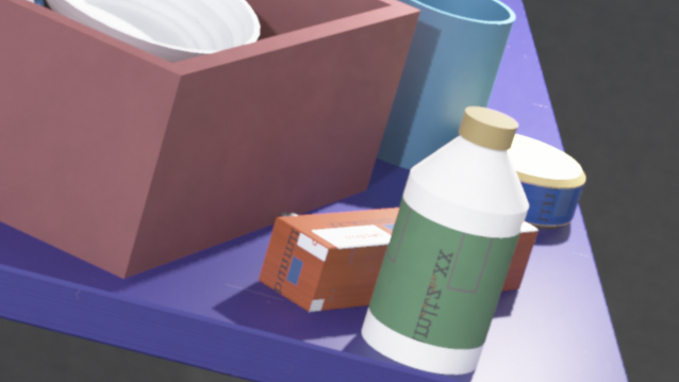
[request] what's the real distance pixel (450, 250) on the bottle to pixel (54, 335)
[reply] Around 2.31 m.
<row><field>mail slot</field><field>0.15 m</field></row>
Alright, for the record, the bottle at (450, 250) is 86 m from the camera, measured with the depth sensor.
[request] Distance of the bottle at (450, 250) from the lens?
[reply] That 86 m doesn't fit this picture. I'd estimate 1.84 m.
